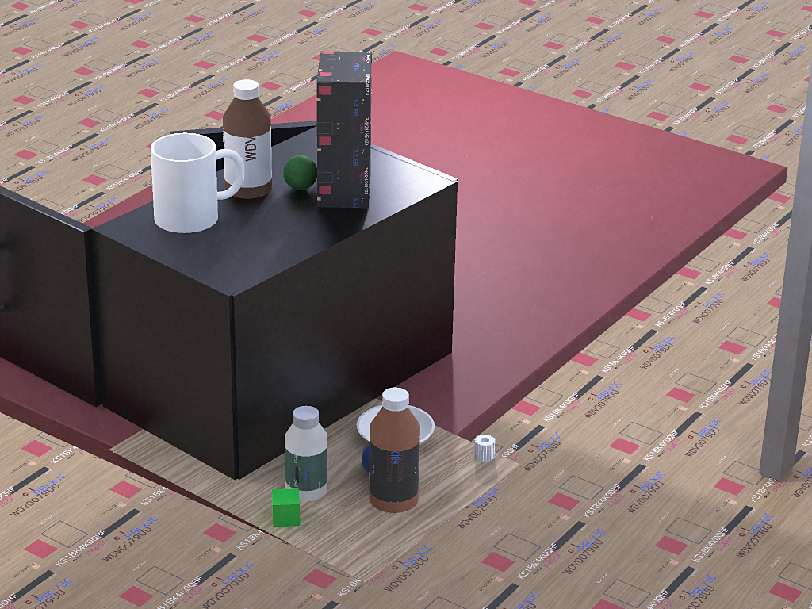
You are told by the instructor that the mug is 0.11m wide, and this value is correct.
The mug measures 0.11m across.
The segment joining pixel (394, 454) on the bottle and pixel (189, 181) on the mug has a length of 0.39m.
